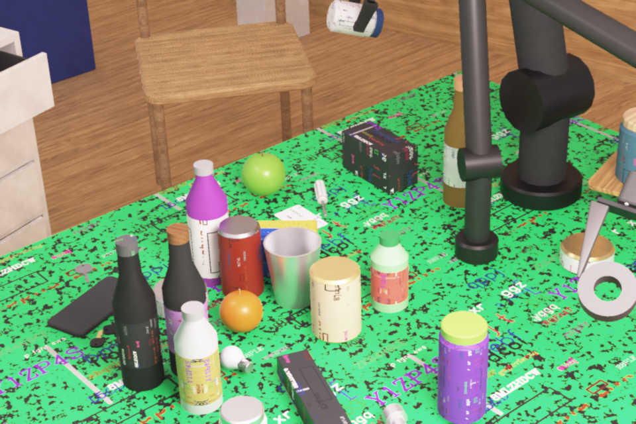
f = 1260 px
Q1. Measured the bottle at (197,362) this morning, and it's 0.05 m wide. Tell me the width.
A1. 0.05 m

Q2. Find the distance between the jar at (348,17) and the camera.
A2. around 2.15 m

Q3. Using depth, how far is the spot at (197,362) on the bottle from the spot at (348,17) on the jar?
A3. around 0.89 m

